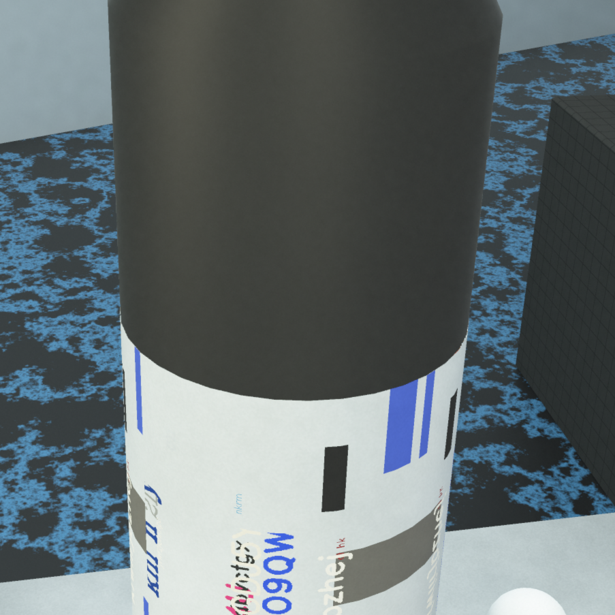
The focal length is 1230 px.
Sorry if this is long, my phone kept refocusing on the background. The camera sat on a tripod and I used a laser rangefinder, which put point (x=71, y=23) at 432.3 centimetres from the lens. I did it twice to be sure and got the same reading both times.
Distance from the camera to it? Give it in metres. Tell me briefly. According to the information above, 4.323 m.
